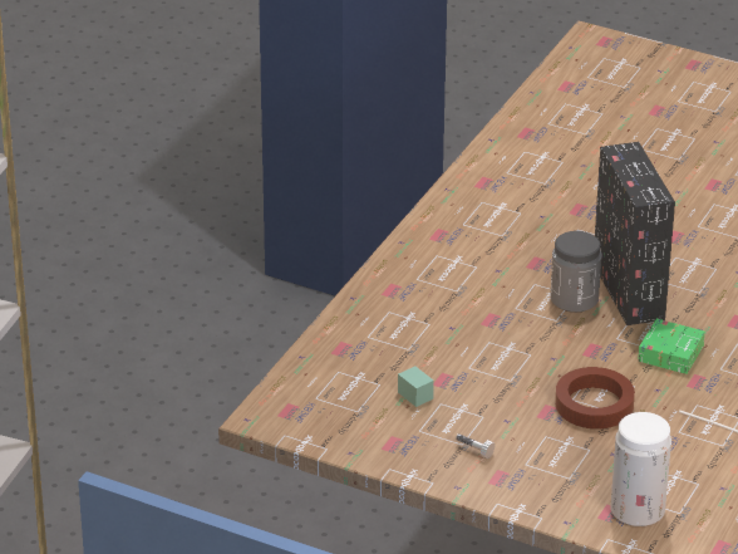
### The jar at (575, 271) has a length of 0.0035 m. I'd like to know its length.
0.0035 m can't be right. It looks like about 0.12 m.

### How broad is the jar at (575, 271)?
0.07 m

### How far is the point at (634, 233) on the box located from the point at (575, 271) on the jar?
0.12 m

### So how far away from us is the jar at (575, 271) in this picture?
4.03 m

